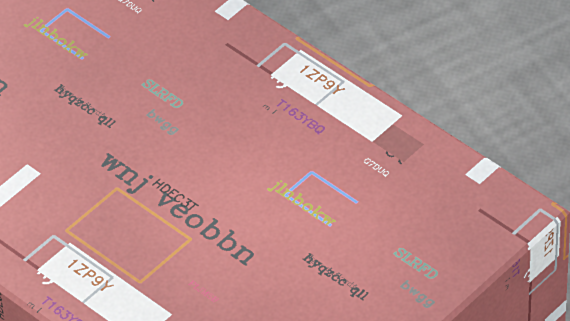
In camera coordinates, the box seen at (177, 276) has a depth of 0.651 m.
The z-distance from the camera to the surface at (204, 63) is 0.682 m.
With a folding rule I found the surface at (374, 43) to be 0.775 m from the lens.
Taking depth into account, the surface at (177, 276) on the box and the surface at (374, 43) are 0.136 m apart.
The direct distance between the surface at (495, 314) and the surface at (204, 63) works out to 0.07 m.
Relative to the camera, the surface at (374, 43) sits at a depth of 0.775 m.
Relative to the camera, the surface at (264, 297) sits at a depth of 0.647 m.
